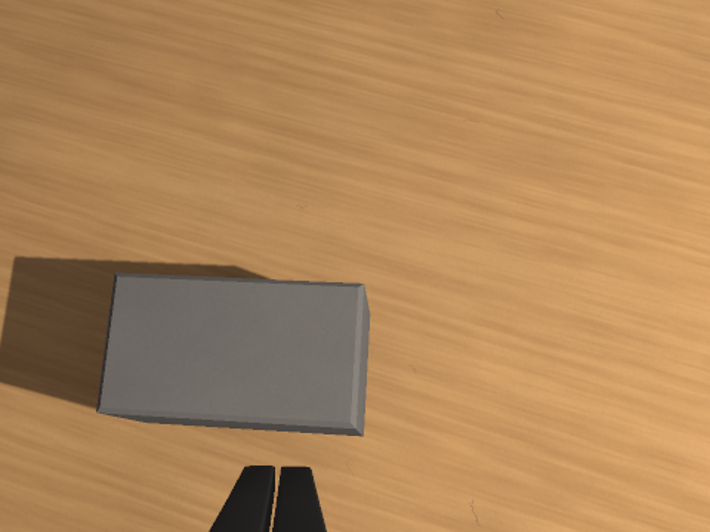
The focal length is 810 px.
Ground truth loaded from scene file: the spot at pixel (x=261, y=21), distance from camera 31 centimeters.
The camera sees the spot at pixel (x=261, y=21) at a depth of 31 centimeters.
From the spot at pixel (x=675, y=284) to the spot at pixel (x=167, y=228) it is 17.7 centimeters.
